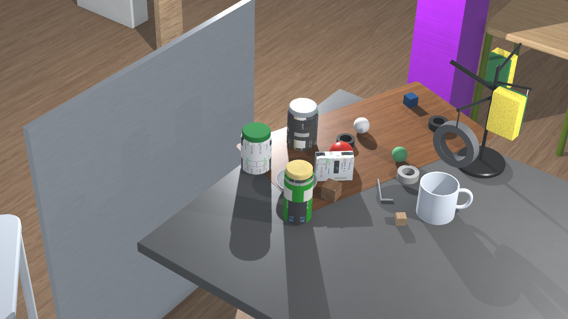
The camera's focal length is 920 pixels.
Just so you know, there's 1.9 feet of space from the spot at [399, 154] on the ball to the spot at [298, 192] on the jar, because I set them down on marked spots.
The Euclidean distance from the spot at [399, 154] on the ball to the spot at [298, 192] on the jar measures 1.9 feet.
